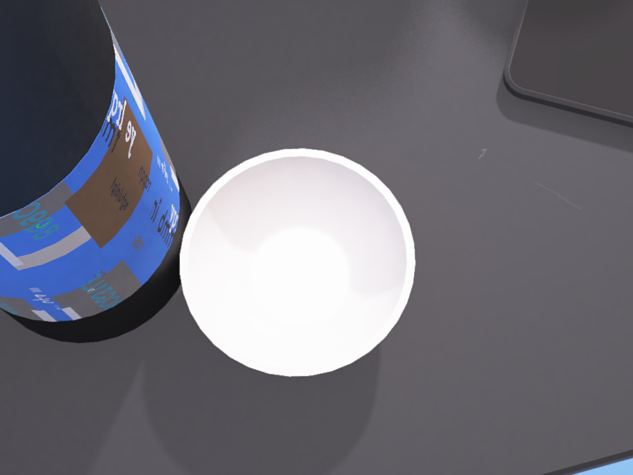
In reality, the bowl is 8.9 cm wide.
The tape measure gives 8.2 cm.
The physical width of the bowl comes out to 8.2 cm.
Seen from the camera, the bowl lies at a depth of 41.7 cm.
